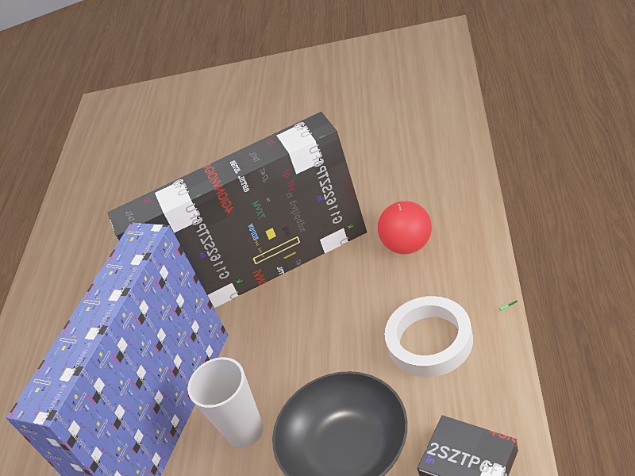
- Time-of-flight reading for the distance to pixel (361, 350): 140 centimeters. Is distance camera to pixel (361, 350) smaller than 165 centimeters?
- Yes
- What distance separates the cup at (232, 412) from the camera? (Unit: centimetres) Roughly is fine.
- Approx. 124 centimeters
